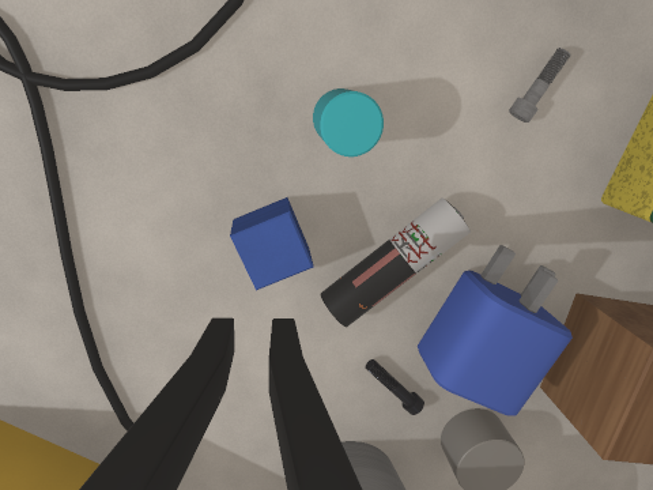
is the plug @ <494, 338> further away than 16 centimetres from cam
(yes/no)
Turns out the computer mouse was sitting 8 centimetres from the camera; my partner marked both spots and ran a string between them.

yes

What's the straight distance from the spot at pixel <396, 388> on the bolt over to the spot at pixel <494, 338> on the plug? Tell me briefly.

~6 centimetres

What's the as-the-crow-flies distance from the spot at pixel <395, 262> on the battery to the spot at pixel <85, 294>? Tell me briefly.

13 centimetres or so.

